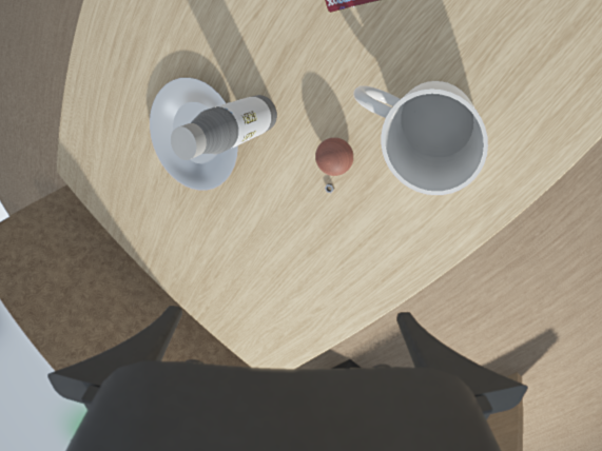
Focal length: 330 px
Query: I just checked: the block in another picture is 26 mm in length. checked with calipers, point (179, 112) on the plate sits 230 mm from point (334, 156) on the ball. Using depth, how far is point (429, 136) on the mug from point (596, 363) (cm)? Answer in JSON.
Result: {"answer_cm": 196.1}
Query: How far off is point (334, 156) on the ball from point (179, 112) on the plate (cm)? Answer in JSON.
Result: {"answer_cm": 23}
